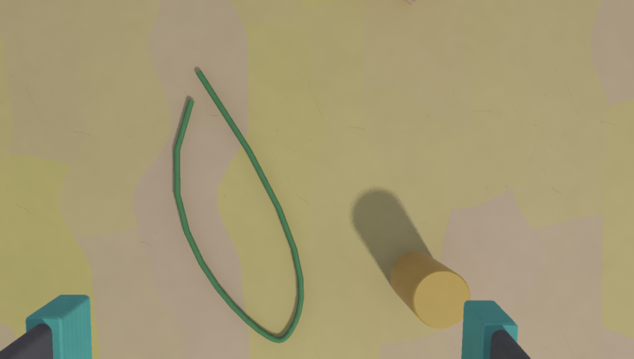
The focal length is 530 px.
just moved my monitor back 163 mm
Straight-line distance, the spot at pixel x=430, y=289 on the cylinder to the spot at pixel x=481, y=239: 76 mm.
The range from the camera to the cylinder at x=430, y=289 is 287 mm.
